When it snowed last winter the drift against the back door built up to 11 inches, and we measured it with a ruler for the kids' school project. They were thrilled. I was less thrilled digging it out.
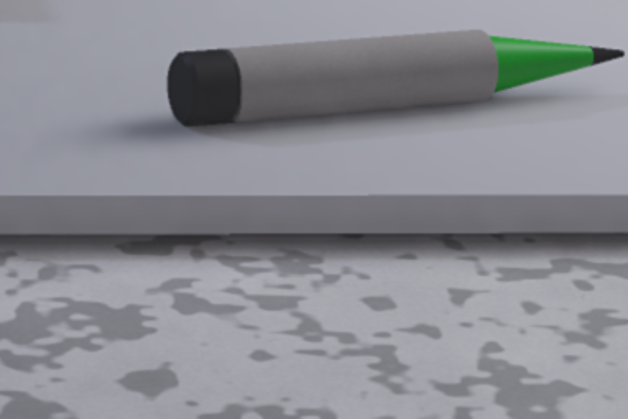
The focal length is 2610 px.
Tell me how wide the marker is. About 0.5 inches
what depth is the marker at About 19.9 inches
